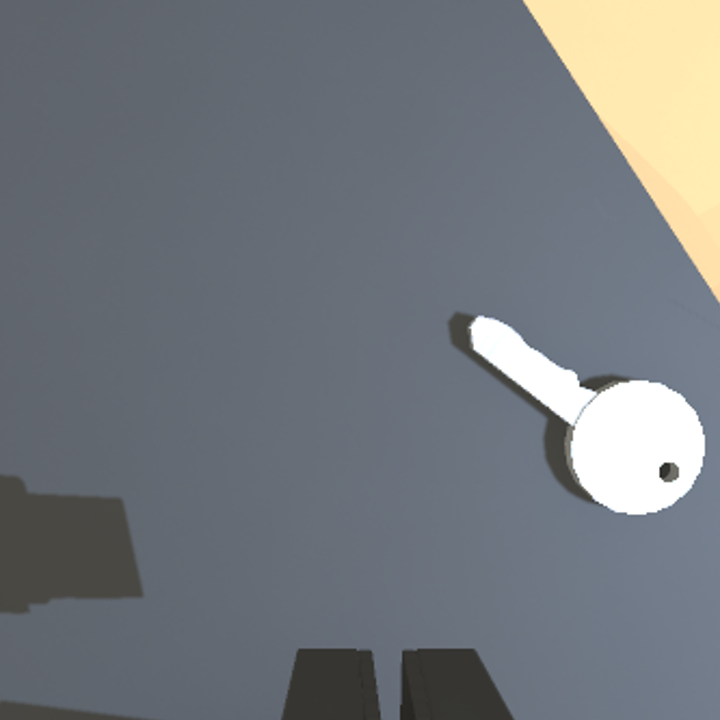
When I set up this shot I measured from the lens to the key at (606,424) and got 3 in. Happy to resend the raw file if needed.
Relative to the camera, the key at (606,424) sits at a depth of 3 in.
